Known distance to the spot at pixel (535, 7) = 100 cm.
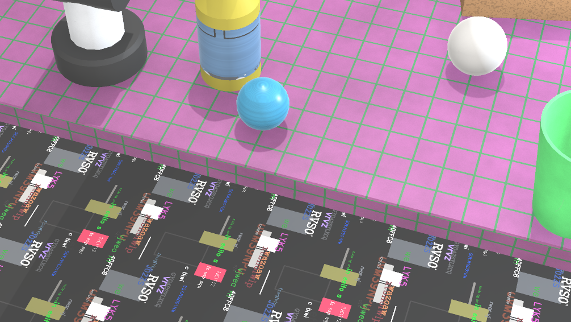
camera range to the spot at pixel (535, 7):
100 cm
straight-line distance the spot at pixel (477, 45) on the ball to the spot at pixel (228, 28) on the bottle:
23.9 cm
